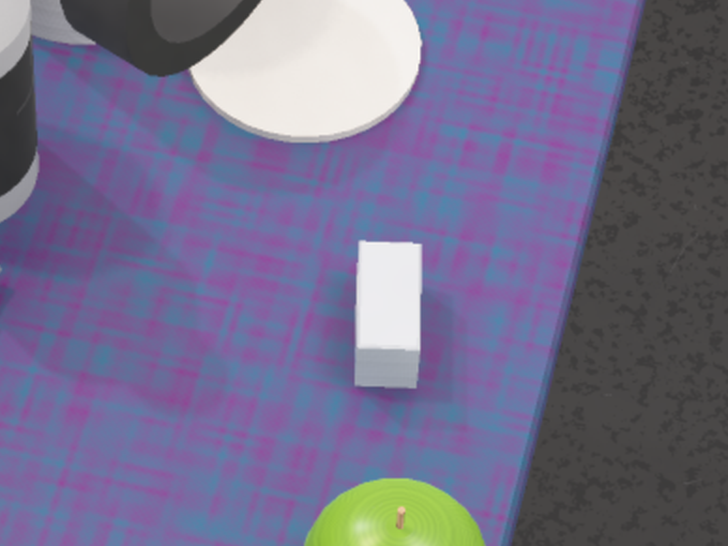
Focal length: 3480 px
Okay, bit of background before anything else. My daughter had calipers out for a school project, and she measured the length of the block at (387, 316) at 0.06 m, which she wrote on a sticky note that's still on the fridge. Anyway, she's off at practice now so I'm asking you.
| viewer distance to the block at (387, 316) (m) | 1.43 |
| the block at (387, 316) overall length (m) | 0.06 |
